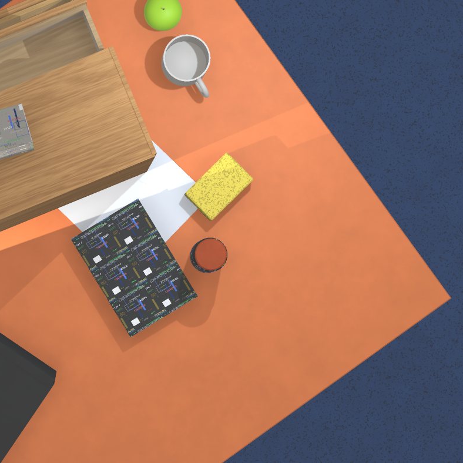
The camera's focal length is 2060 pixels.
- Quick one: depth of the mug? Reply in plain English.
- Looks like 383 cm.
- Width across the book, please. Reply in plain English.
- Looks like 15 cm.
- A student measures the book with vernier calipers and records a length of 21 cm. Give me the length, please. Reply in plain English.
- 21 cm, going by the figure you gave.
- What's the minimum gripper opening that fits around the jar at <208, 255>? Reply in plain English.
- 7 cm
